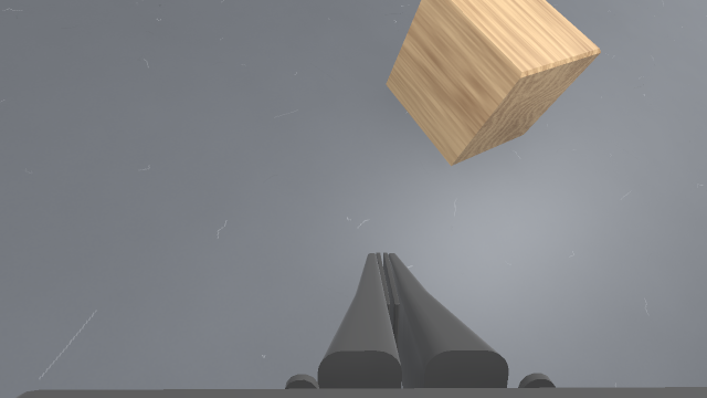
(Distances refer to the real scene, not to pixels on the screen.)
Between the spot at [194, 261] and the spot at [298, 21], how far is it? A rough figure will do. 0.13 meters.
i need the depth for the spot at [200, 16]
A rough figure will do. 0.17 meters.
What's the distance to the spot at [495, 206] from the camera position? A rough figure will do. 0.16 meters.
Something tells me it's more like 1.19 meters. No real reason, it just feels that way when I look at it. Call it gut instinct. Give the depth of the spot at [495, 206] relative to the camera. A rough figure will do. 0.16 meters.
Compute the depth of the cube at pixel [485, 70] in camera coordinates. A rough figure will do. 0.13 meters.
